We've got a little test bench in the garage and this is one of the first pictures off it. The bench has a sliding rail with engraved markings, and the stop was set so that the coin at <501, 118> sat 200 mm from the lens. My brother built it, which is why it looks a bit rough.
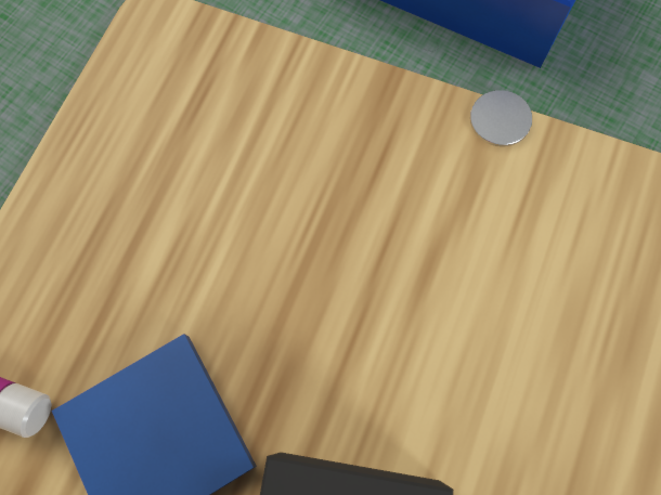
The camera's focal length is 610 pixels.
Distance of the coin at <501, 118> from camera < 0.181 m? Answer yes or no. No
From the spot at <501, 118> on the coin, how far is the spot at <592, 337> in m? 0.075 m
